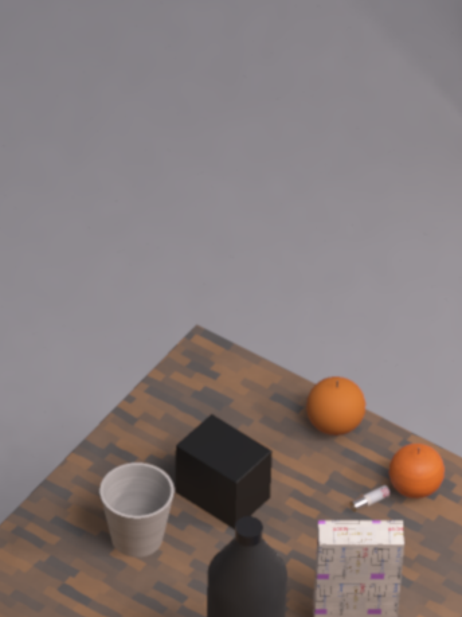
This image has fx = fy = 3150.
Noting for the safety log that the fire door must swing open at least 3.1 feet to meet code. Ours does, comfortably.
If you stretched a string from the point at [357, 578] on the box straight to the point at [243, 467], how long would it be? 0.8 feet
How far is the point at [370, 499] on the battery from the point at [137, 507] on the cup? 0.9 feet
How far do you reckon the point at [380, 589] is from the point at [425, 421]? 3.9 feet
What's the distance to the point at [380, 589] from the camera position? 11.9 feet
